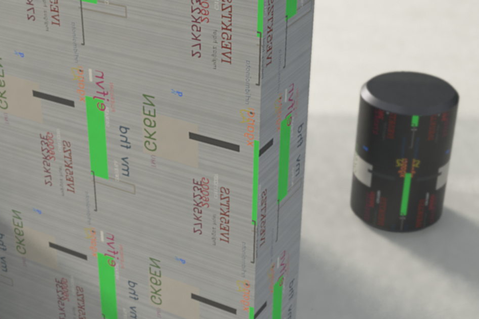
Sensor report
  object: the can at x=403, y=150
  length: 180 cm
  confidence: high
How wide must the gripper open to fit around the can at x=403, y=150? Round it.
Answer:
Approx. 7 cm.
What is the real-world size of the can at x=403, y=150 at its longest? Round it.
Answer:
180 cm can't be right. It looks like about 13 cm.
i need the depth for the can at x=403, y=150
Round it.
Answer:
Approx. 70 cm.
